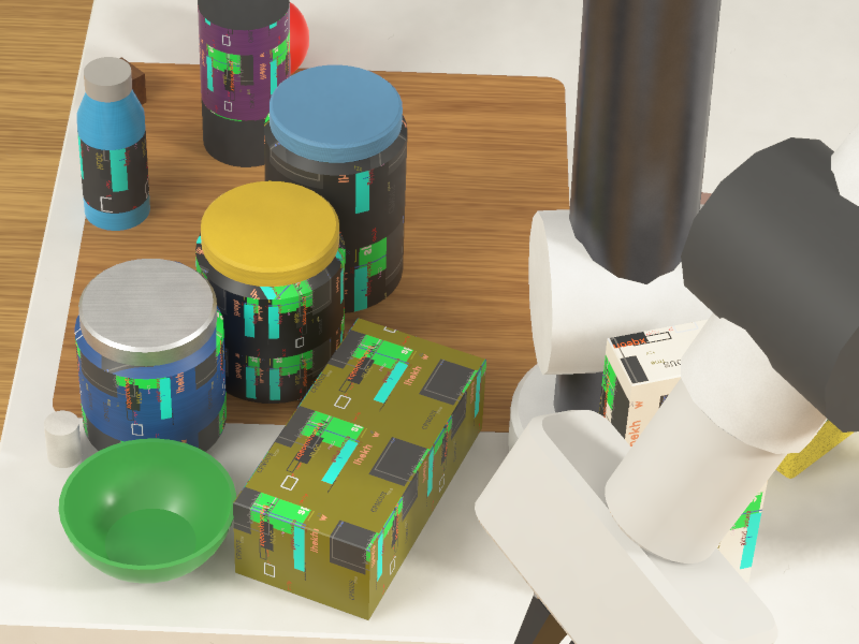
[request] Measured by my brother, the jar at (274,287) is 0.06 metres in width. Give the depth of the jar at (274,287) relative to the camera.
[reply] 1.1 metres
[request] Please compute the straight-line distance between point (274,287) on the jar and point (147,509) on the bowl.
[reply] 0.11 metres
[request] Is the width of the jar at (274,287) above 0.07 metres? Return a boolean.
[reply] False
